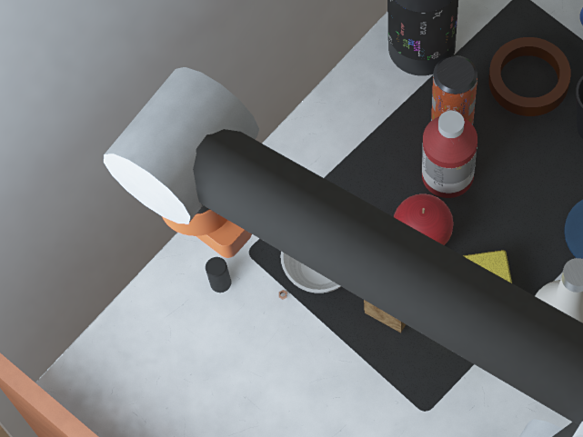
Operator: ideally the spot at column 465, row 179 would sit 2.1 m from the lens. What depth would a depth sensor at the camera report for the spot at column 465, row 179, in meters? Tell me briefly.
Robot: Depth: 1.822 m.
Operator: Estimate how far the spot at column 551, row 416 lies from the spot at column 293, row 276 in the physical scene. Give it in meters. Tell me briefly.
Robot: It comes to 0.347 m.
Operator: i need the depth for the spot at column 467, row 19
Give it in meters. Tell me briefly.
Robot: That's 1.961 m.
